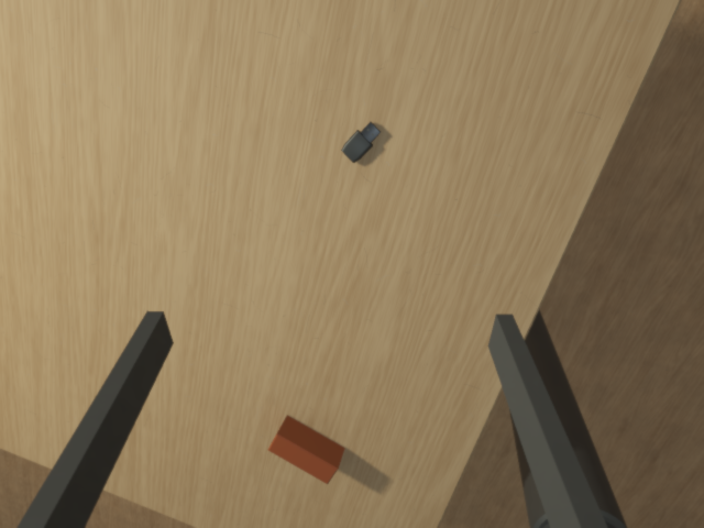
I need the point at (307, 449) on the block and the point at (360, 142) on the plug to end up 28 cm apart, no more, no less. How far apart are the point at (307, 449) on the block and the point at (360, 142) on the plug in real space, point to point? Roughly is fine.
31 cm
